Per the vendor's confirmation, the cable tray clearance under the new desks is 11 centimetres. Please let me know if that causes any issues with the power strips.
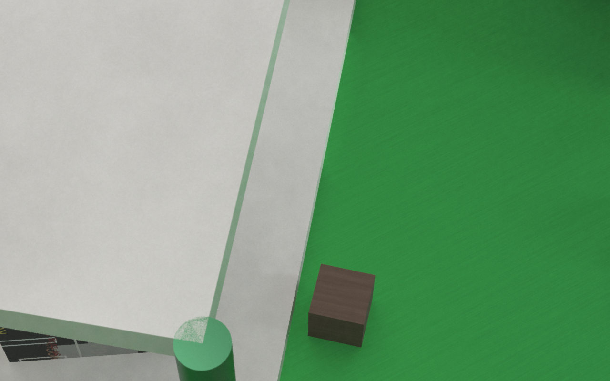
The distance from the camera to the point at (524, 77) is 74 centimetres.
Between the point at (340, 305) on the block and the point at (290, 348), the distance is 4 centimetres.
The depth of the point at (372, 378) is 65 centimetres.
